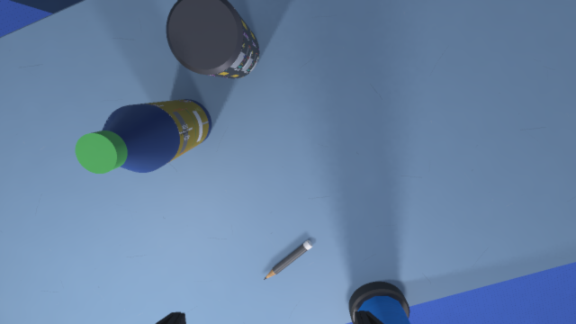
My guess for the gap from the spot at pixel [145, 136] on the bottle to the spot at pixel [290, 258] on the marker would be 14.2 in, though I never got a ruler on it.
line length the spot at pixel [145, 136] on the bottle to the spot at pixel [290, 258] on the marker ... 10.8 in
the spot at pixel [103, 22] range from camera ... 13.6 in
